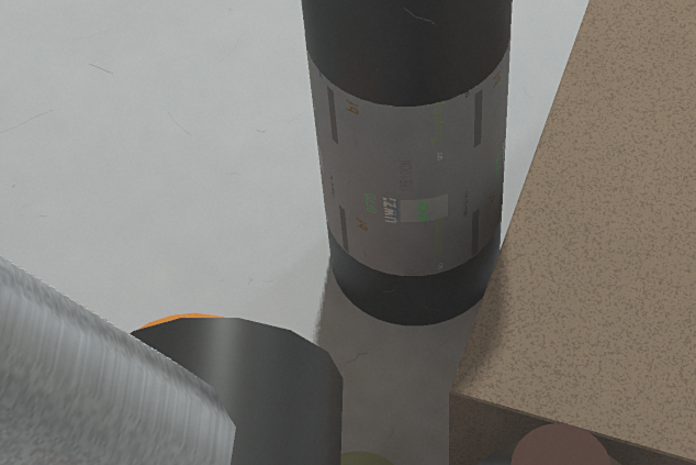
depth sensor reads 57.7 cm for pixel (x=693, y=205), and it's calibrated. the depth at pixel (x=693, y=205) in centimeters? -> 57.7 cm
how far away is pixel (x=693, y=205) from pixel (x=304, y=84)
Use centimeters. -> about 22.7 cm
